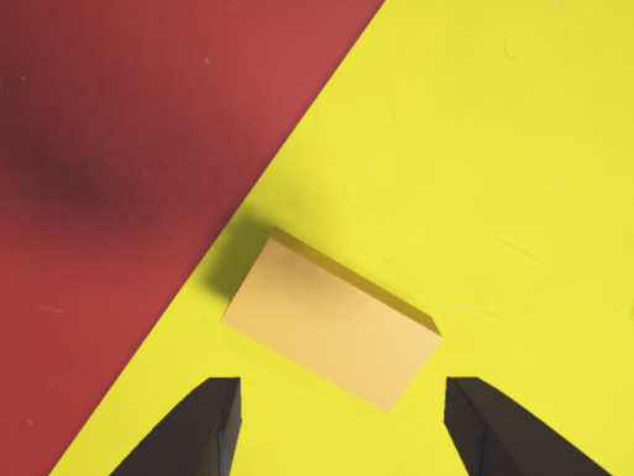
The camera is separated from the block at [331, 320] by 20 centimetres.
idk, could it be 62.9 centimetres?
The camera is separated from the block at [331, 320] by 20 centimetres.
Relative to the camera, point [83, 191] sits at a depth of 21.1 centimetres.
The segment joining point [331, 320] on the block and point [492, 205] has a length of 7.9 centimetres.
